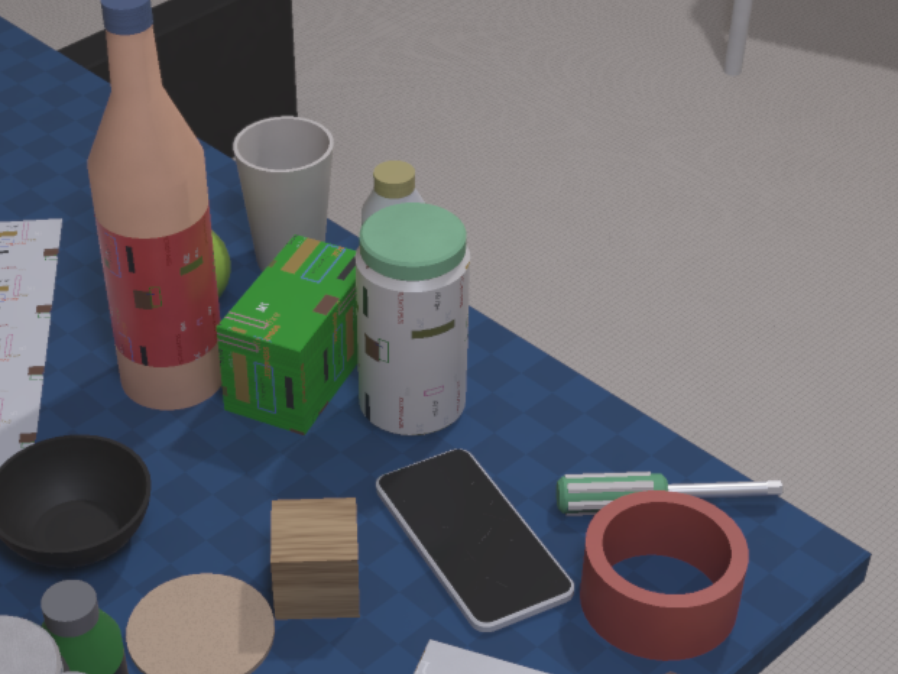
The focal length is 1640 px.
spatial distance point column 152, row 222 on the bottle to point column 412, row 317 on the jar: 17.8 cm
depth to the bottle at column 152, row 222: 105.6 cm
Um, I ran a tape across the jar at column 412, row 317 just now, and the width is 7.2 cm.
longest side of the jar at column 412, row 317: 15.9 cm
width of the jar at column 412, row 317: 7.2 cm
